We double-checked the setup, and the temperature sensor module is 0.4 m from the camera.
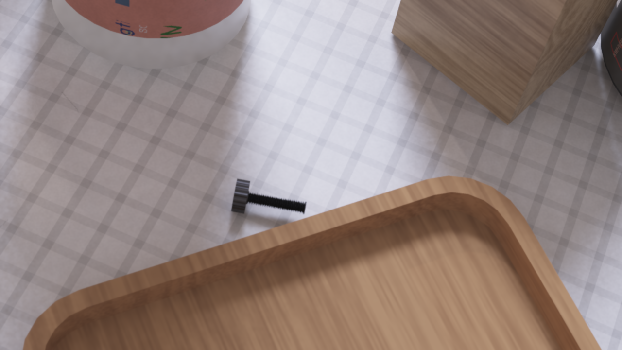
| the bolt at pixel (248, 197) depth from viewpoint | 0.348 m |
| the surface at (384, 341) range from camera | 0.333 m |
